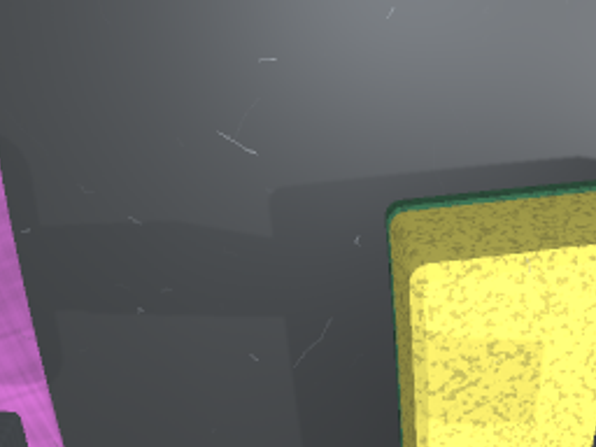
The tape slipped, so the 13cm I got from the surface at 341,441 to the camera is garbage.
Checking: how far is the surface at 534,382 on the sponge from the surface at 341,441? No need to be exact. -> 6cm
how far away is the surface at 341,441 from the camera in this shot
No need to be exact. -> 16cm
